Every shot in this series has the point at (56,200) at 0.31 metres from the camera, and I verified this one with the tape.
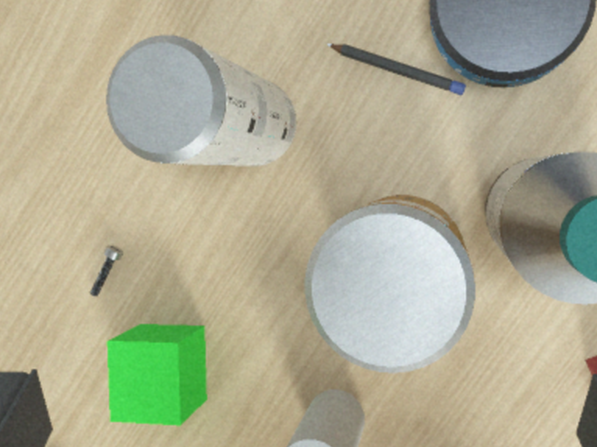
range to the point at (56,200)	0.31 metres
